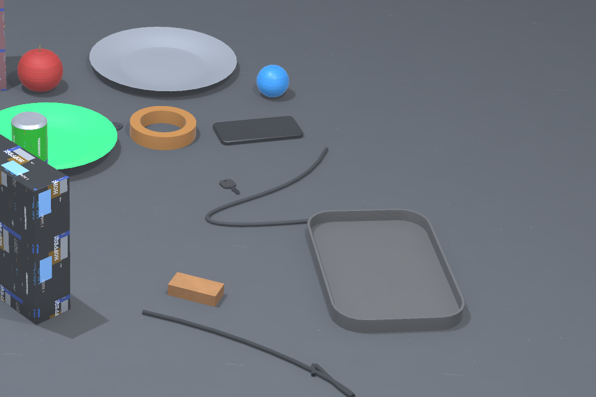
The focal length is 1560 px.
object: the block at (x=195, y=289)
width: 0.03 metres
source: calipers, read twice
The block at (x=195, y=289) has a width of 0.03 metres.
